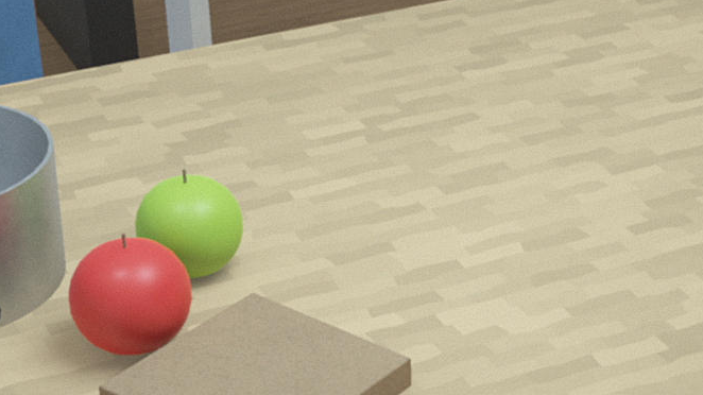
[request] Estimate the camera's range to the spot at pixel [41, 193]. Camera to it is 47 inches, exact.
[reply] 47 inches
